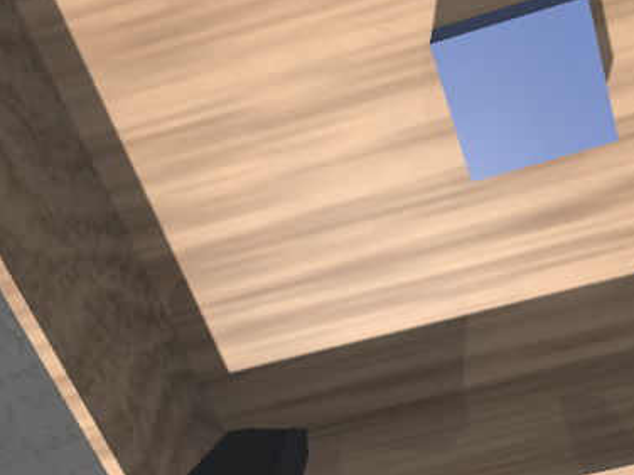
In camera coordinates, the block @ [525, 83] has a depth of 16 cm.
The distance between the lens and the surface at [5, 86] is 18 cm.
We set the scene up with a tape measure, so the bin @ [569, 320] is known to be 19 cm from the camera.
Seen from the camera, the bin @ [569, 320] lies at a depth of 19 cm.
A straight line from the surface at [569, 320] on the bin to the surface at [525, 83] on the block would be 7 cm long.
